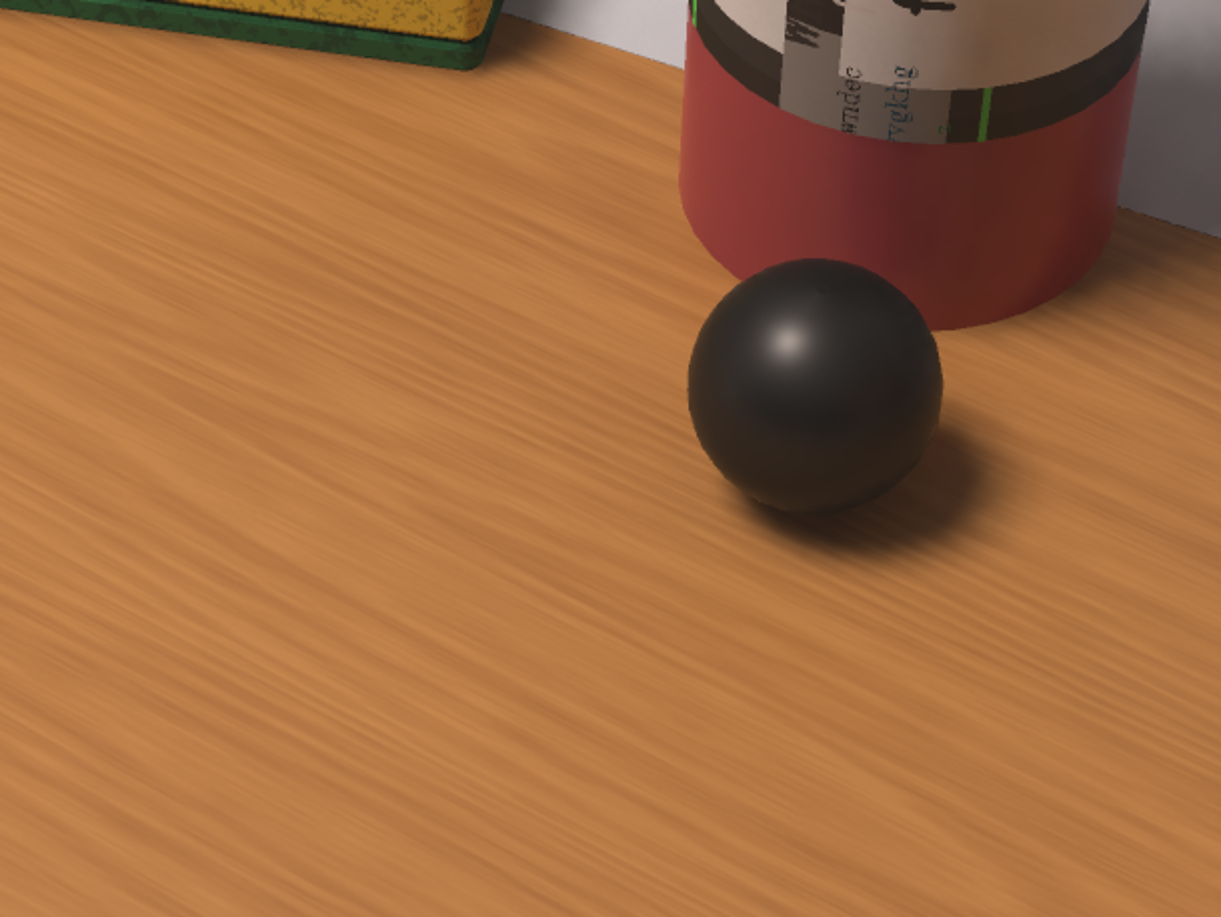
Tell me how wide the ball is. 3.9cm
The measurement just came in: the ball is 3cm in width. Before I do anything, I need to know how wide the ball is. 3cm
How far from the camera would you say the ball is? 42.6cm
